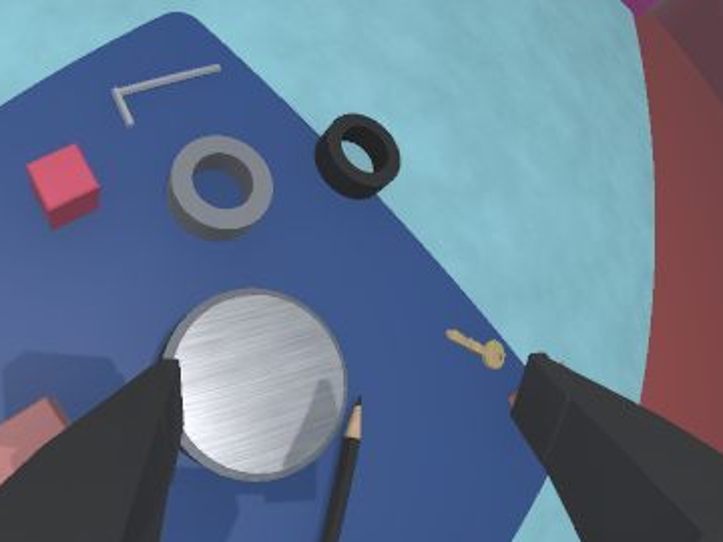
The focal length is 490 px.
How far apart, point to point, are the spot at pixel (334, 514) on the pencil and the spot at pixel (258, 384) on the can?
3.3 inches

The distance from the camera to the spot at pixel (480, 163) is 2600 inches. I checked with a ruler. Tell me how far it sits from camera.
About 14.3 inches, going by the photo. Is 2600 inches a typo?

